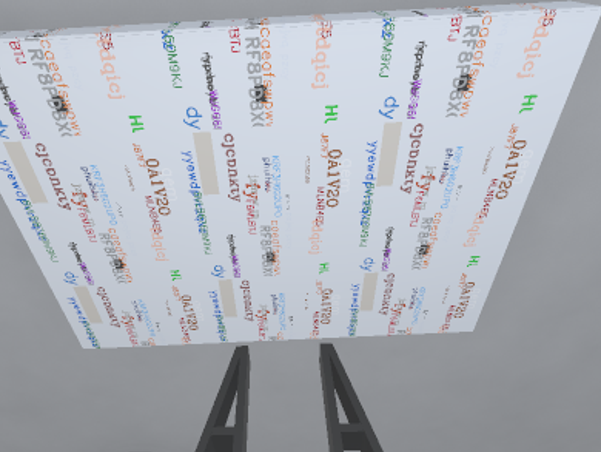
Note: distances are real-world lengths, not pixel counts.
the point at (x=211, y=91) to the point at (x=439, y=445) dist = 368 mm
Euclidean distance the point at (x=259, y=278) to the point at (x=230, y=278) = 16 mm
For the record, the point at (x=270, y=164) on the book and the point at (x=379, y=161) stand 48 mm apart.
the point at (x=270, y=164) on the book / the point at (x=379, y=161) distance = 48 mm
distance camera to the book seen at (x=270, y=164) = 180 mm
